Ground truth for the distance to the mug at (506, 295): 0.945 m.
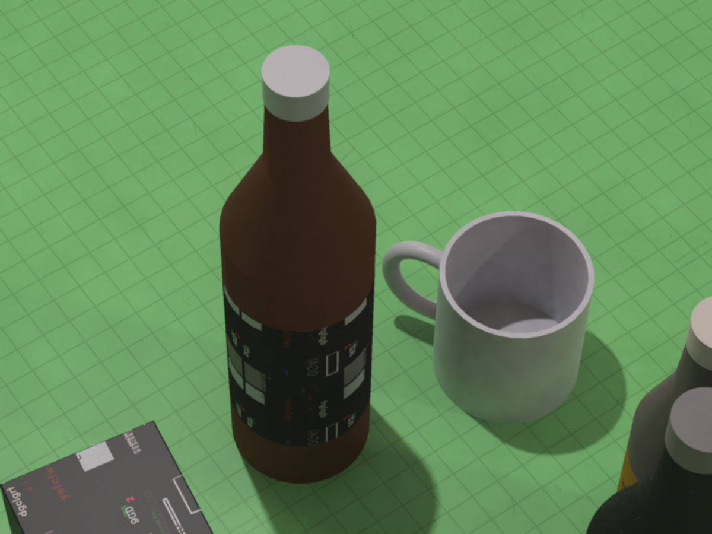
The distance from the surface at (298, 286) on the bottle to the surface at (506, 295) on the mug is 0.183 m.
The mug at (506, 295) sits 0.945 m from the camera.
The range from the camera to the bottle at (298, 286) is 0.784 m.
